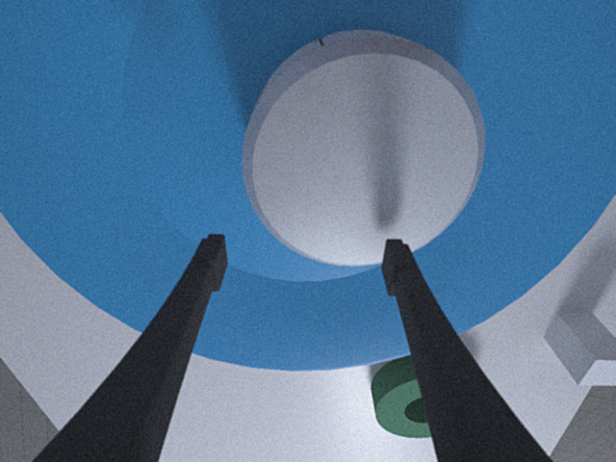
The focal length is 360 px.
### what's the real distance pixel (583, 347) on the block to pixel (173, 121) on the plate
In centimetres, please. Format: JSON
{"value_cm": 23.7}

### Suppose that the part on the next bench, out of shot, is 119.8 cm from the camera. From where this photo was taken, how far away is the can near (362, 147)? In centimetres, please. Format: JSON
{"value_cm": 11.9}

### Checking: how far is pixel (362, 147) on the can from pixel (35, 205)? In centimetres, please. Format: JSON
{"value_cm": 14}

